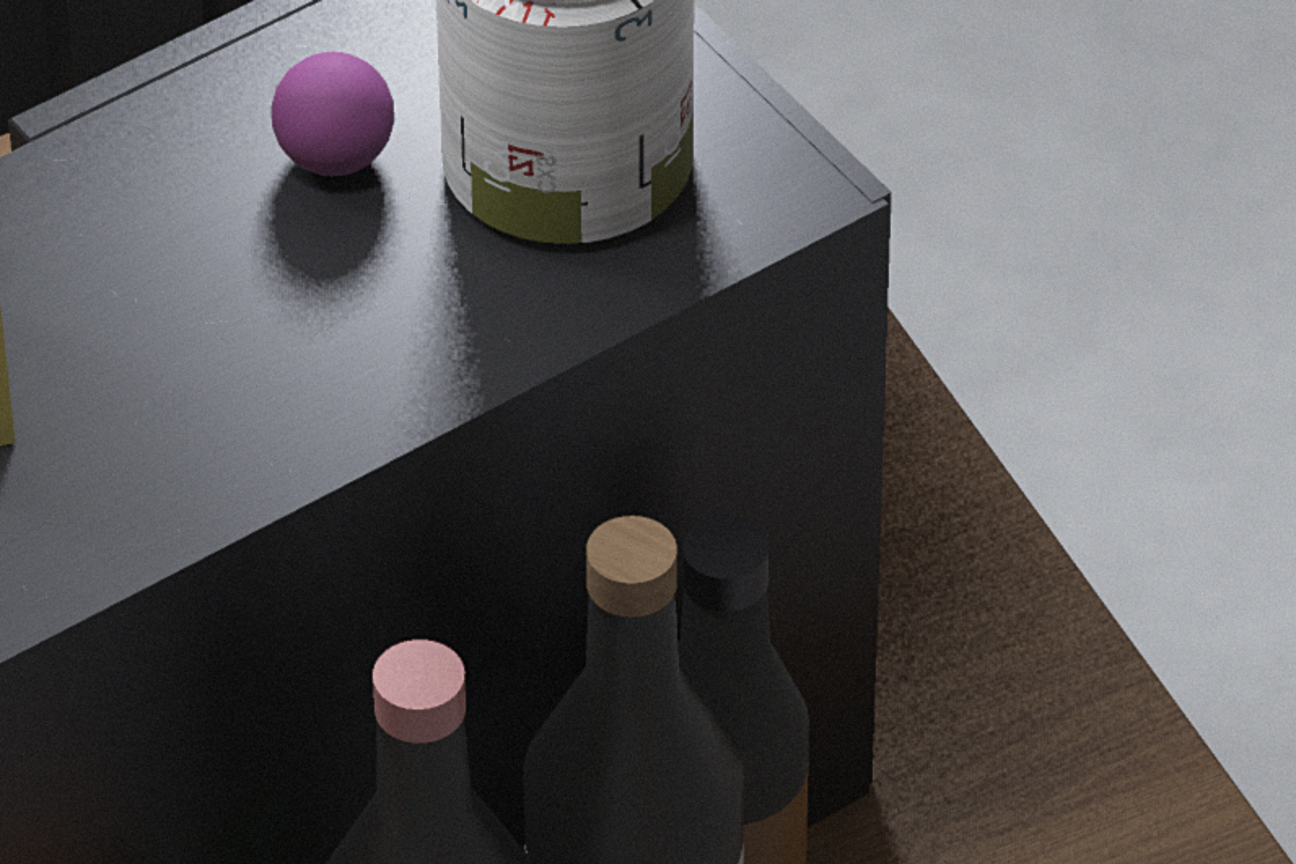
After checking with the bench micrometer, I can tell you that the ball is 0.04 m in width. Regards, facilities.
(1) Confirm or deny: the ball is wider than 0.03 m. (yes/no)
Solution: yes
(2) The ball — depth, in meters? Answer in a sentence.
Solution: That's 2.25 m.
